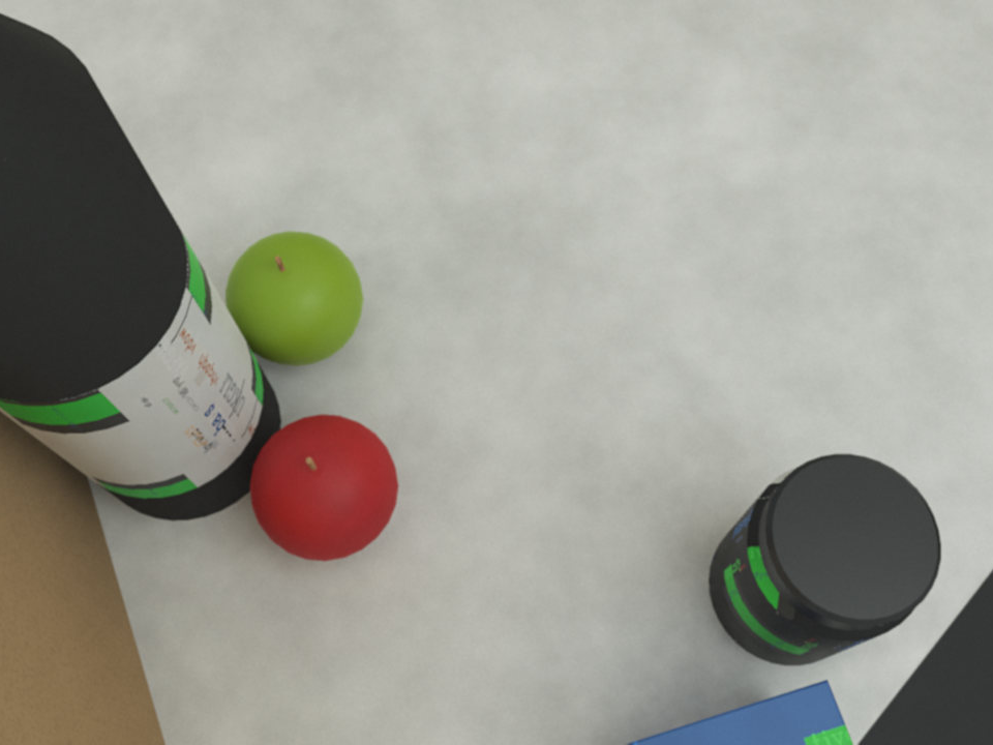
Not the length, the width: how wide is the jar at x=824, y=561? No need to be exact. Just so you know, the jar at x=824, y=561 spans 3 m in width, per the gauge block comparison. About 3 in, going by the photo. Is 3 m a typo?
